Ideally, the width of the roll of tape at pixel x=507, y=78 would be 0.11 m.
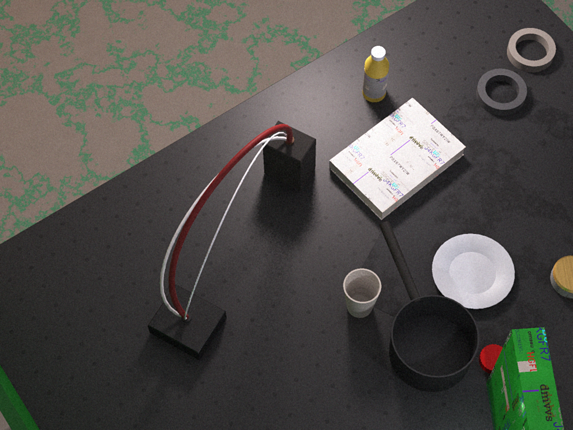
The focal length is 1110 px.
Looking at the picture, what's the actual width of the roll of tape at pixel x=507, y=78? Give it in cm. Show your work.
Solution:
Distance ≈ 248.7 cm
Opposite edges: (478, 85), (524, 99)
Span in the image = sqrt((524 - 478)^2 + (99 - 85)^2) = 48 px
Physical span = distance * span in the image / focal length = 248.7 * 48 / 1110 = 10.8 cm
